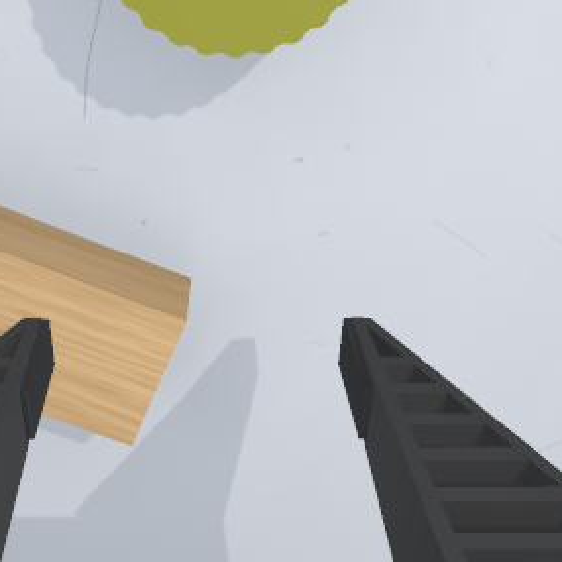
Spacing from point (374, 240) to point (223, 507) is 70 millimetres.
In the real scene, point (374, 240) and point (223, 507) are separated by 70 millimetres, point to point.
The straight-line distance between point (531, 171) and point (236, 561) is 107 millimetres.
